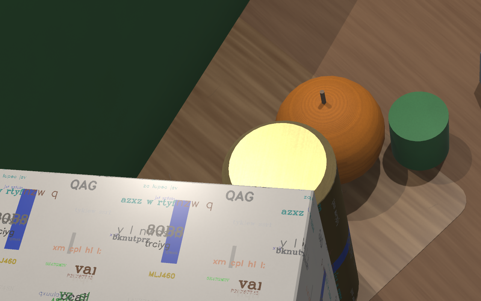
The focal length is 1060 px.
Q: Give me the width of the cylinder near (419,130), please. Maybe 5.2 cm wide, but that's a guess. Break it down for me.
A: Distance from the camera ~ 59.9 cm
Edges: (389, 131), (448, 130)
Span in the image = sqrt((448 - 389)**2 + (131 - 130)**2) = 59 px
True span = distance from the camera * span in the image / focal length = 59.9 * 59 / 1060 = 3.3 cm
